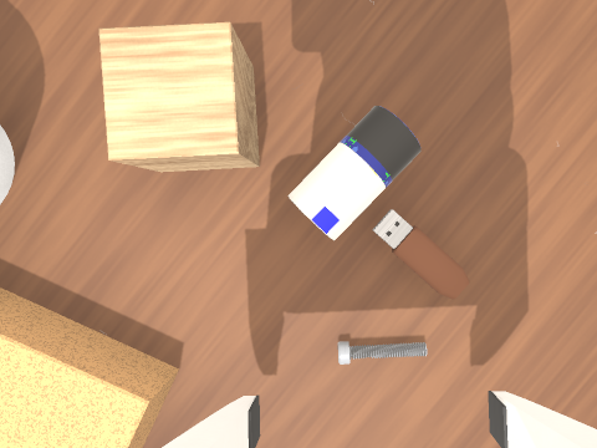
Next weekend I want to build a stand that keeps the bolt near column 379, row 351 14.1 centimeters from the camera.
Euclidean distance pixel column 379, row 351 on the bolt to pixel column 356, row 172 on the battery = 7.7 centimeters
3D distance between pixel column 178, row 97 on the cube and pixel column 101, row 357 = 10.6 centimeters
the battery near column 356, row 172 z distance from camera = 14.7 centimeters
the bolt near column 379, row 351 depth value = 16.8 centimeters
